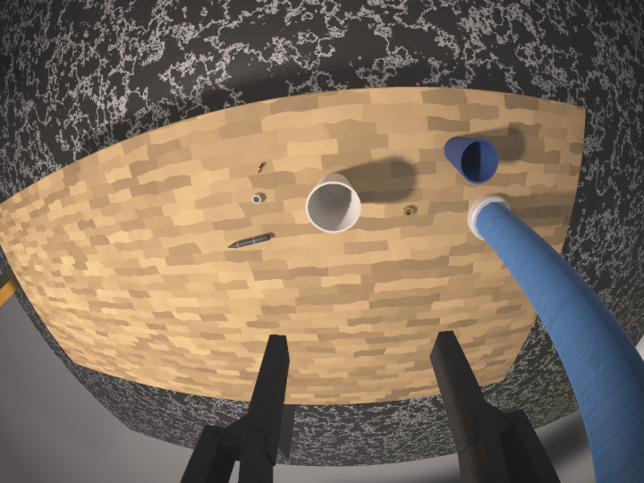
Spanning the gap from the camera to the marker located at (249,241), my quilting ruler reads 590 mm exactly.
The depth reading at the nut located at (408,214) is 548 mm.
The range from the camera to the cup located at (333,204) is 540 mm.
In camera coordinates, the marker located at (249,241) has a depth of 590 mm.
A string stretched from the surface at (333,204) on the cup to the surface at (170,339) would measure 734 mm.
